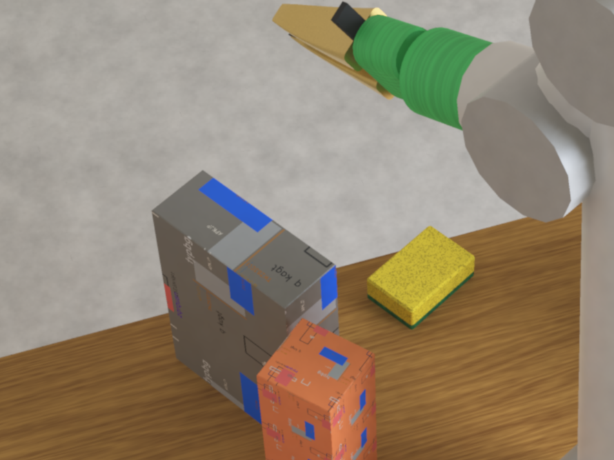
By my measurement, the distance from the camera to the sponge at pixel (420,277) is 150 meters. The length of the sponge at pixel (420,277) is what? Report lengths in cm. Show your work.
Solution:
150 meters can't be right, so I'll go by the picture.
Depth ≈ 174.4 cm
Edge pixels: (383, 309), (457, 244)
Size in pixels = √((457 - 383)² + (309 - 244)²) = 98 px
Focal length ≈ 1870 px
Physical size = depth · size in pixels / focal length = 174.4 · 98 / 1870 = 9.1 cm
